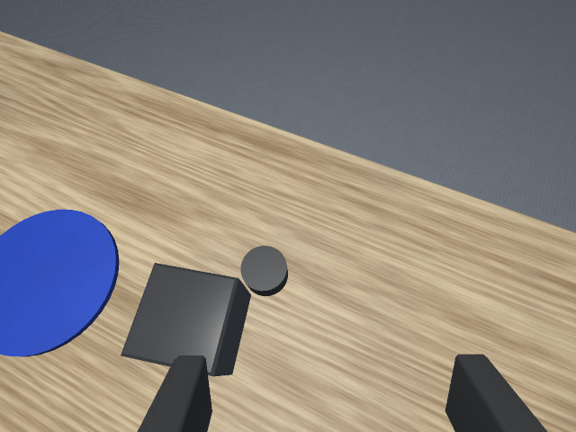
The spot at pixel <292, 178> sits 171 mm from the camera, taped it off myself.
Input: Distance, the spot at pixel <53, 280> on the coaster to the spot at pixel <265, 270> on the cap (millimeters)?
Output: 98 mm
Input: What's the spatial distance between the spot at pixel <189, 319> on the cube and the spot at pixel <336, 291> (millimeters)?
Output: 64 mm
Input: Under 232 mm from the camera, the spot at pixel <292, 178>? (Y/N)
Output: Y
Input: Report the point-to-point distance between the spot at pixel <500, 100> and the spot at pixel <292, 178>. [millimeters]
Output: 1188 mm
